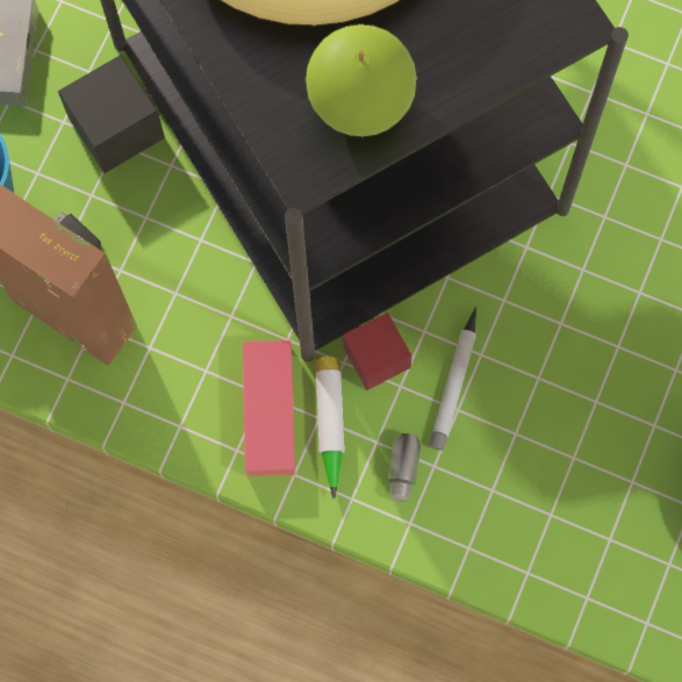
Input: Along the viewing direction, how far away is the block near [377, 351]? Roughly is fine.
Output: about 4 ft
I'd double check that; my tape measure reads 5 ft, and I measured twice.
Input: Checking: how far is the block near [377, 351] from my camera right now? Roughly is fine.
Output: 5 ft
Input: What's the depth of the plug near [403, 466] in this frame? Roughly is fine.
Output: about 5 ft
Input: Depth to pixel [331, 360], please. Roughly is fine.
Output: about 5 ft
